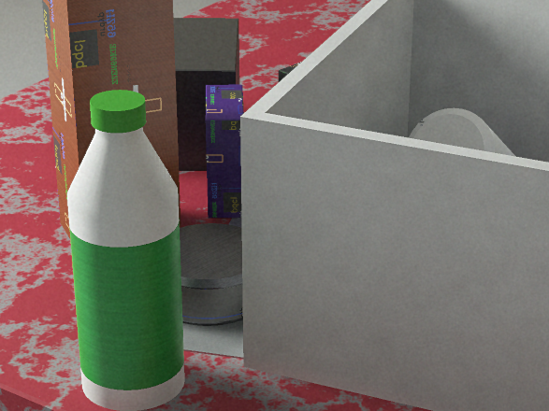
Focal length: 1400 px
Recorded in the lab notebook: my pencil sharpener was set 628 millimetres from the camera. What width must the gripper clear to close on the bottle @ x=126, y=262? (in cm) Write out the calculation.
Distance ≈ 79.5 cm
Edge pixels: (72, 254), (178, 246)
Apparent span = √((178 - 72)² + (254 - 246)²) = 106 px
Actual span = distance · apparent span / focal length = 79.5 · 106 / 1400 = 6.0 cm
